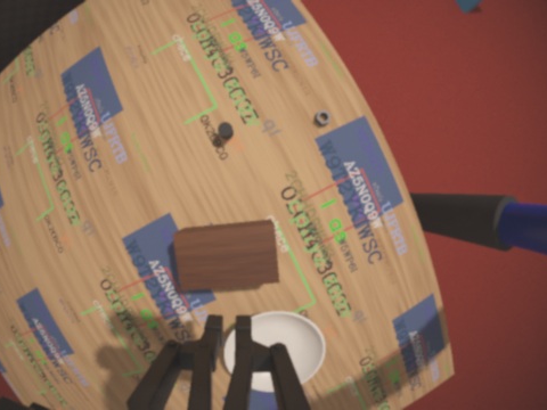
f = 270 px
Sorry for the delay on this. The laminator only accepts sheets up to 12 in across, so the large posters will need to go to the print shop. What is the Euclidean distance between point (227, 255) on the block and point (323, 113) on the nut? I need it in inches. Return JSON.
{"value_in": 7.7}
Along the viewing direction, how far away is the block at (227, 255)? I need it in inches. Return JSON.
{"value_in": 10.4}
